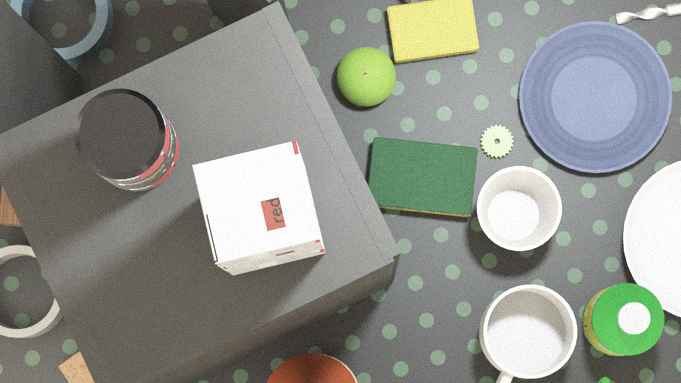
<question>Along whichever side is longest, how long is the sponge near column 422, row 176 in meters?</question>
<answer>0.11 m</answer>
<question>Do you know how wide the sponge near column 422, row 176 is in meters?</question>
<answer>0.07 m</answer>
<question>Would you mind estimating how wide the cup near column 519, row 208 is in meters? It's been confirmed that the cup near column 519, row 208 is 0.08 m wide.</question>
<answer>0.08 m</answer>
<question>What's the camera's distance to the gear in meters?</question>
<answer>2.22 m</answer>
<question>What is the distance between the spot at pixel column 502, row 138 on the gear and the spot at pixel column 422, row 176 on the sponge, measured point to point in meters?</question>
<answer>0.09 m</answer>
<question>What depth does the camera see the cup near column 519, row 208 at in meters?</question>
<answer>2.22 m</answer>
